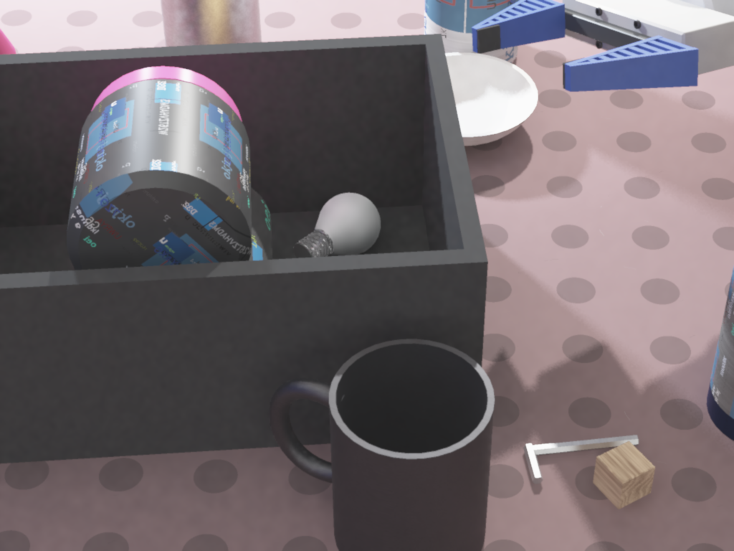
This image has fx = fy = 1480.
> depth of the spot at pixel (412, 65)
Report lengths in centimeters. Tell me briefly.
Estimated at 84.8 cm.
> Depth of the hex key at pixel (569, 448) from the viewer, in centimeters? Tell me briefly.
Maybe 76.4 cm.
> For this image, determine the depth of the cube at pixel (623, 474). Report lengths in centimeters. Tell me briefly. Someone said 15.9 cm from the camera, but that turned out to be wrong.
Somewhere near 72.8 cm.
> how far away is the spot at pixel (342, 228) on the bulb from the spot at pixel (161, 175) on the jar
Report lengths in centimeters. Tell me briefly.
About 18.5 cm.
